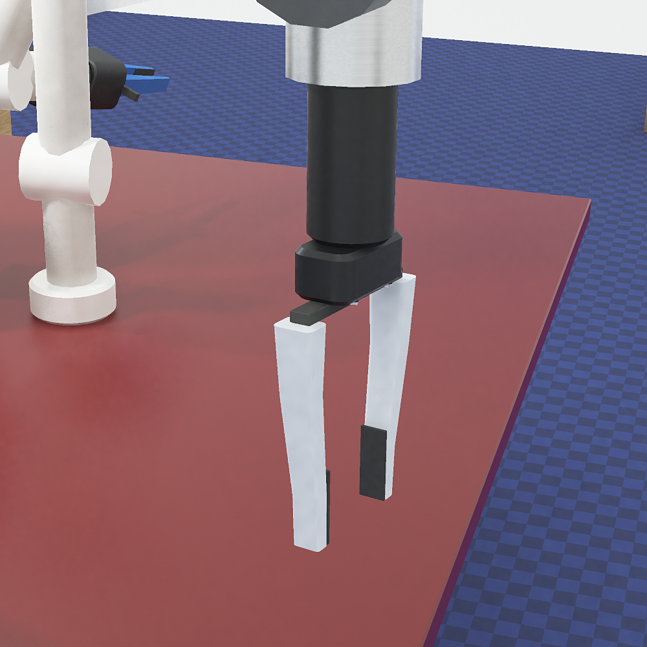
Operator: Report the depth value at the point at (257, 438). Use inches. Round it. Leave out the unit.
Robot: 46
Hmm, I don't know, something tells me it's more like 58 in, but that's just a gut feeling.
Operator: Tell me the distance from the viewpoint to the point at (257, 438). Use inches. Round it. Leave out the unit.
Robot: 46
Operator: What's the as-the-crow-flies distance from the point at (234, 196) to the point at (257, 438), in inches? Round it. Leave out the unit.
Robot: 25
